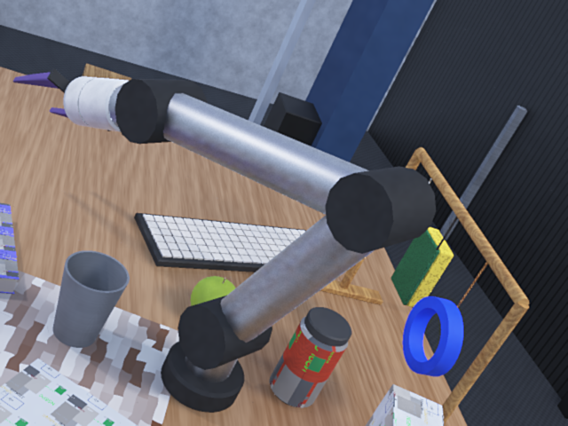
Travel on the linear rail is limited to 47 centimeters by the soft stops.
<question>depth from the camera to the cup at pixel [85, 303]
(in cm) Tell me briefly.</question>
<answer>The depth of the cup at pixel [85, 303] is 93.6 centimeters.</answer>
